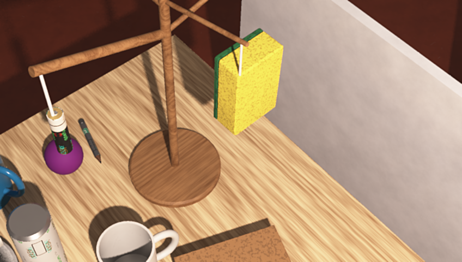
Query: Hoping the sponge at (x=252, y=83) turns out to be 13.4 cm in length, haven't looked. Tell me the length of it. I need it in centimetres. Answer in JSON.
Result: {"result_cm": 12.1}
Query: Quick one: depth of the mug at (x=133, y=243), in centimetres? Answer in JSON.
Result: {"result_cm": 89.6}
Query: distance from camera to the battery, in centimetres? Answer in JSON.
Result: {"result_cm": 73.3}
